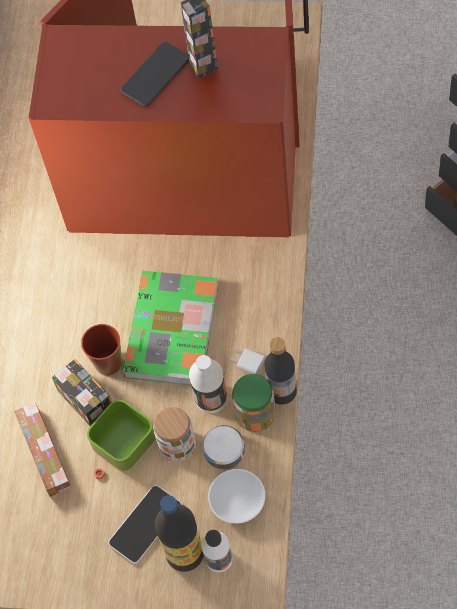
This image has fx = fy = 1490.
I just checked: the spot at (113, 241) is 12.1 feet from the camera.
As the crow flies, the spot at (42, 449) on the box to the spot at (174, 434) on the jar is 1.1 feet.
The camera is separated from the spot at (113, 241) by 12.1 feet.
